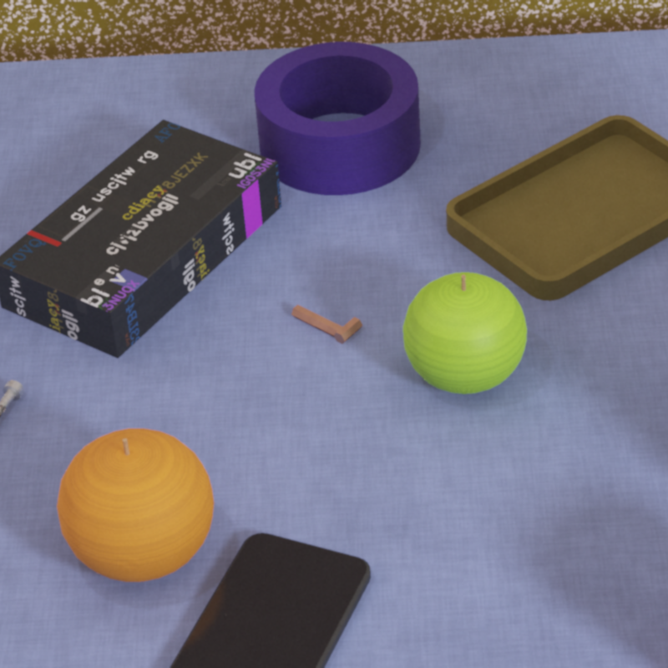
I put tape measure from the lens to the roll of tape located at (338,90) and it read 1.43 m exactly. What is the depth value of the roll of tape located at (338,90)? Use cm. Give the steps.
Depth = 143.0 cm (from the question)
So the depth is 143.0 cm.
